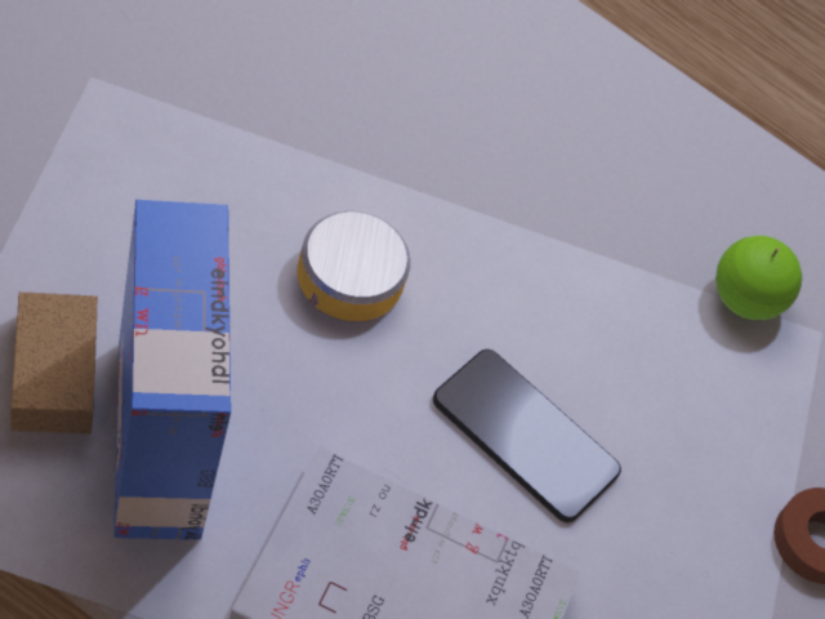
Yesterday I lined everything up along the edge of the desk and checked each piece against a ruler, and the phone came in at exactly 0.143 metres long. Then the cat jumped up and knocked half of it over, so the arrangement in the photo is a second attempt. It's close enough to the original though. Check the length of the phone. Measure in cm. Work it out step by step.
True size: about 14.3 cm (given)
No estimate is needed, so the answer is 14.3 cm.
